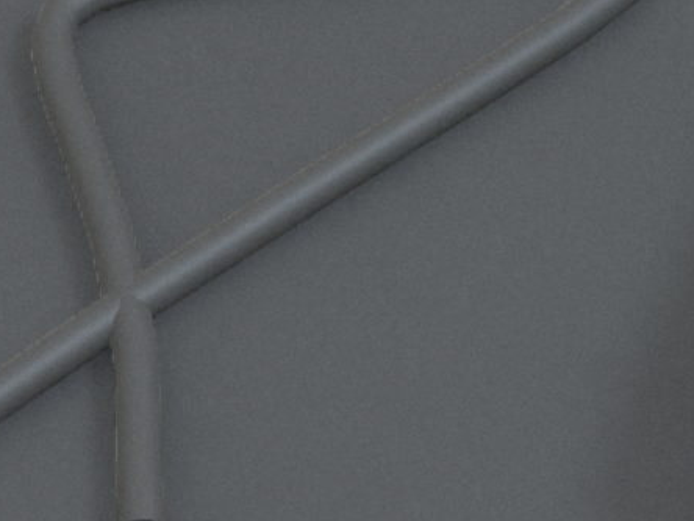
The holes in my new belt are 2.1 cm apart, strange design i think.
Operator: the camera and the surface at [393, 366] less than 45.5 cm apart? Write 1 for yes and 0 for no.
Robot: 1
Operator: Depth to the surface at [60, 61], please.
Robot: Its depth is about 39.8 cm.
